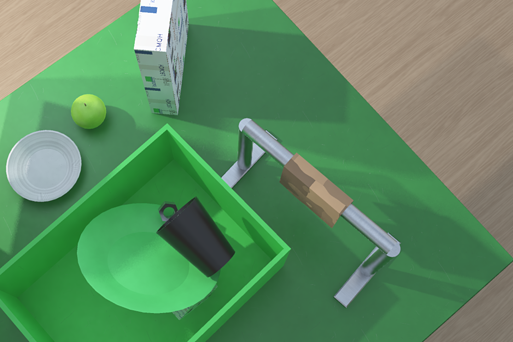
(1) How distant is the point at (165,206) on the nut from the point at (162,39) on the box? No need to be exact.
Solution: Approx. 30 cm
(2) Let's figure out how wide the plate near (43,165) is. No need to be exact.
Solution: Approx. 14 cm
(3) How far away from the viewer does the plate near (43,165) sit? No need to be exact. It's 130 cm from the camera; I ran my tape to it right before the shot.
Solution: 130 cm
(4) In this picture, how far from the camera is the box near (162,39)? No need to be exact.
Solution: Approx. 109 cm
